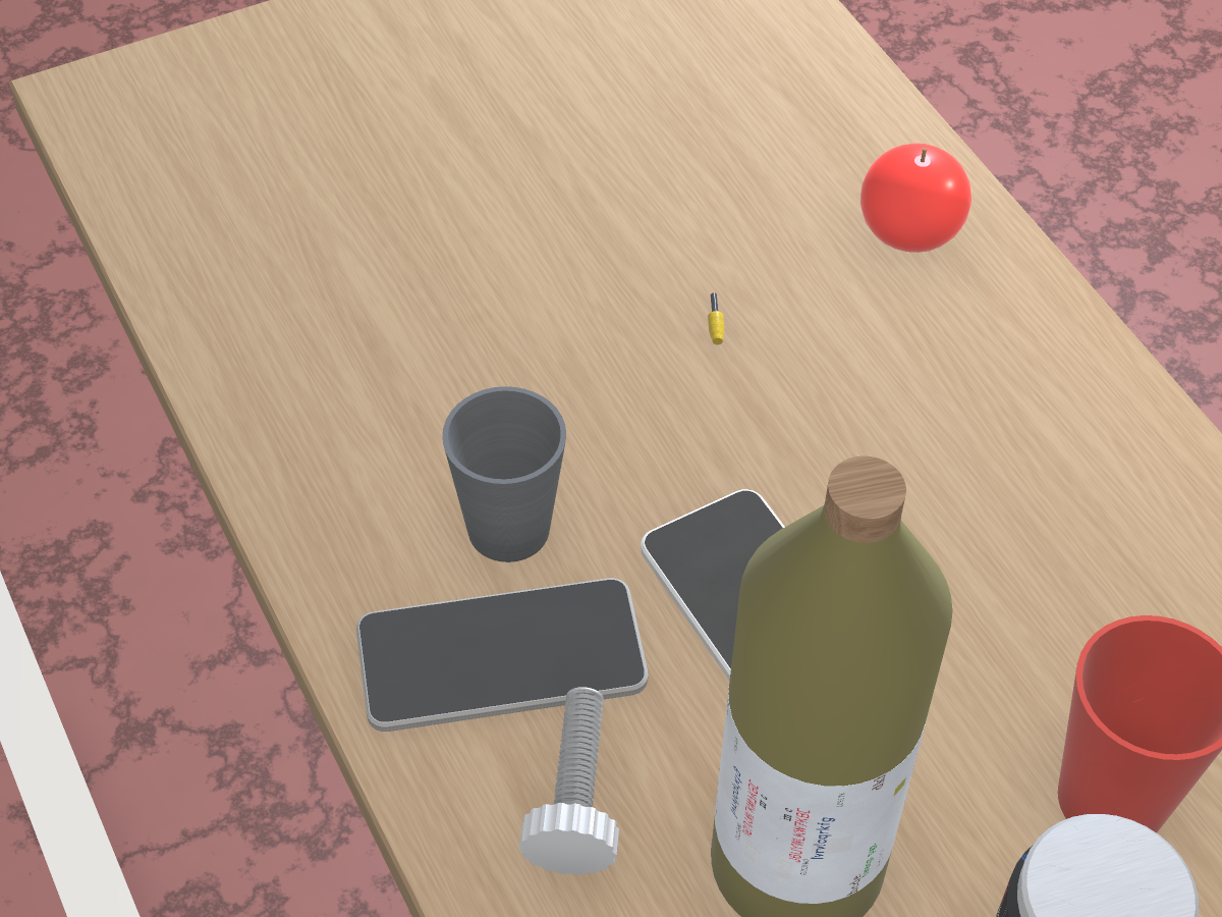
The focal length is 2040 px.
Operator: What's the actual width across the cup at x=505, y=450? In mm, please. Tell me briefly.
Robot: The cup at x=505, y=450 measures 60mm across.
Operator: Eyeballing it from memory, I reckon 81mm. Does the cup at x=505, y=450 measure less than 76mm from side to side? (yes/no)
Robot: yes
